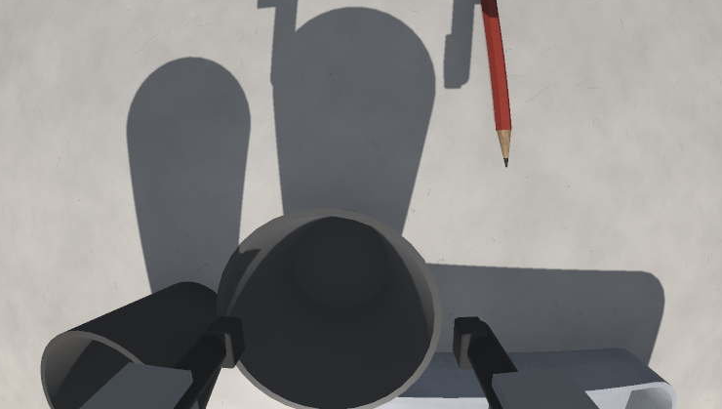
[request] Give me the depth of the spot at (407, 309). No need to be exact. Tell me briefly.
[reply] 8in, roughly.
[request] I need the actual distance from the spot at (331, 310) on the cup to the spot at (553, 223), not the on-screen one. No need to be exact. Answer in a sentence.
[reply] I get 6in.
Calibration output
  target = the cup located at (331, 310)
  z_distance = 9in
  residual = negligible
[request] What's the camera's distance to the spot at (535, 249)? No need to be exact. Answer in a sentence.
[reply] The camera is 9in from the spot at (535, 249).
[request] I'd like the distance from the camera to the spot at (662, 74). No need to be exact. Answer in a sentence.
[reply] The camera is 8in from the spot at (662, 74).
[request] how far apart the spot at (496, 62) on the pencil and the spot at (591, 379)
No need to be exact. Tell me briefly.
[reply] Straight line: 8in.
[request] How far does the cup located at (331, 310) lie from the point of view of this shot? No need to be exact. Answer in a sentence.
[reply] The camera is 9in from the cup located at (331, 310).
